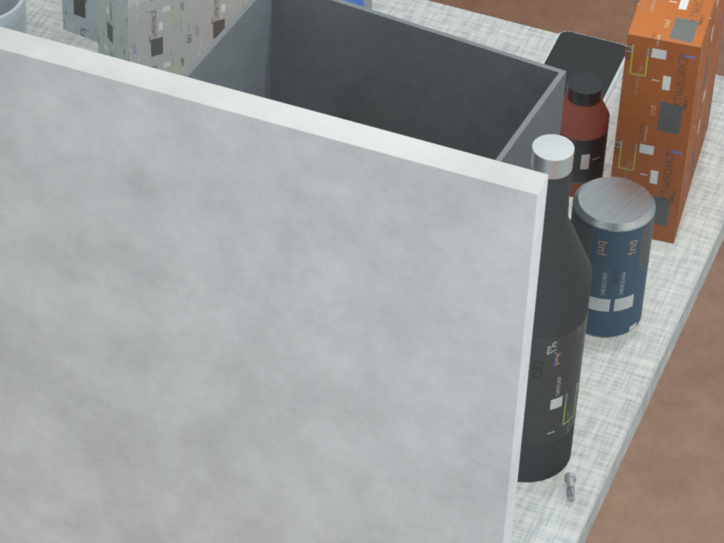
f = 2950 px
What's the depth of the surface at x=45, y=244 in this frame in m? approx. 1.87 m
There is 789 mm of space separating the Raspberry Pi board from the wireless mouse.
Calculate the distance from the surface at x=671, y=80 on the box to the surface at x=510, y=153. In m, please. approx. 0.21 m
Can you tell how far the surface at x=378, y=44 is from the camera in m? approx. 2.37 m
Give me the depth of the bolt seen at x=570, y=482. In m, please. approx. 2.26 m
